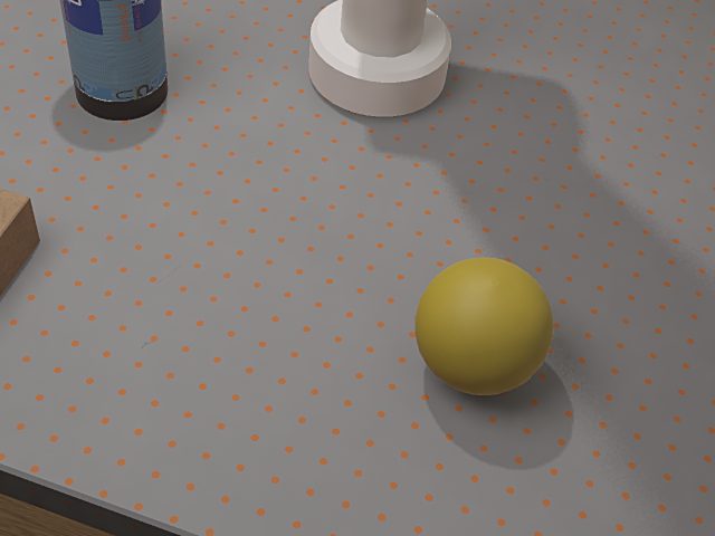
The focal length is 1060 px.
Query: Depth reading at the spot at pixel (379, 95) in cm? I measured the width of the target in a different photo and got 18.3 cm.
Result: Roughly 63.5 cm
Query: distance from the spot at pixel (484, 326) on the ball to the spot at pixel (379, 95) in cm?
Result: Roughly 20.8 cm
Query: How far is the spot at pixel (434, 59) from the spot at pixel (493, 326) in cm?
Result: Roughly 22.2 cm
